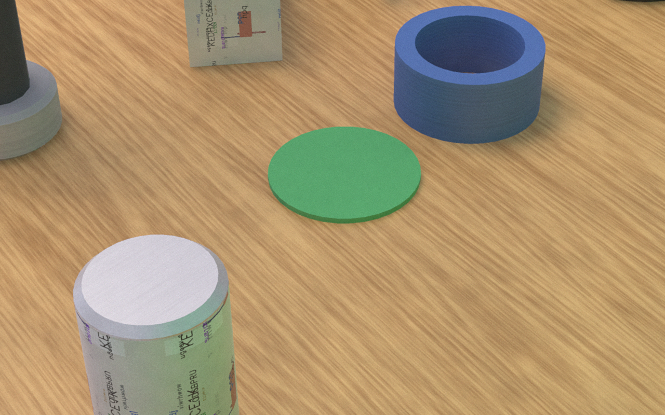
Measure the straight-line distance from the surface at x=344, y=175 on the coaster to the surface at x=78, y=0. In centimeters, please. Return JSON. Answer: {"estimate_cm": 32}
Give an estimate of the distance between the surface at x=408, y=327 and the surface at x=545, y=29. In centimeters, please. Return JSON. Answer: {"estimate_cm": 35}
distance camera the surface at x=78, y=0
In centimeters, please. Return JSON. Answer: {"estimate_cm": 106.4}
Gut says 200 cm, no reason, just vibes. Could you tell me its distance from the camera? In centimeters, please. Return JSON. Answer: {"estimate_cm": 106.4}
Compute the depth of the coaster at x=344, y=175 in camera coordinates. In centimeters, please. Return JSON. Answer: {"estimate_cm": 87.3}
